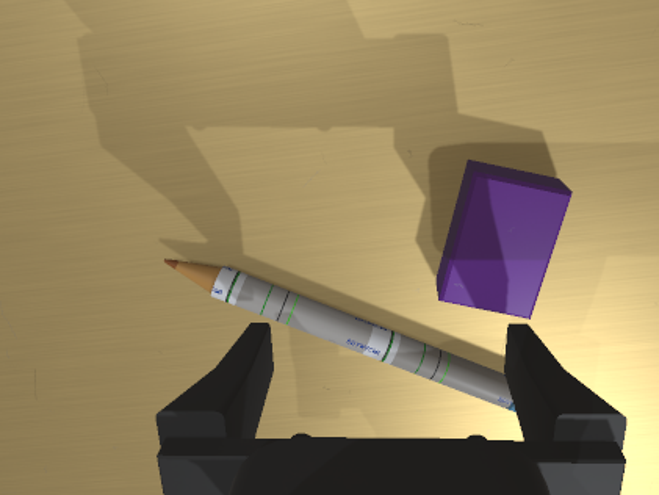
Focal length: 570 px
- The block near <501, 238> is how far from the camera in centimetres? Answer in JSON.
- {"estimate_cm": 16.1}
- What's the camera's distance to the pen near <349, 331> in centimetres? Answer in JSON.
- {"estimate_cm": 18.5}
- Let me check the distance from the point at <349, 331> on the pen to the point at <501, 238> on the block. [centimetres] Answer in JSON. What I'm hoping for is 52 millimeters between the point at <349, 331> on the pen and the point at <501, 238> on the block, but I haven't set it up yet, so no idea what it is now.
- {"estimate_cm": 5.7}
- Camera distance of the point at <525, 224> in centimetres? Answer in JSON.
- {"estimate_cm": 15.8}
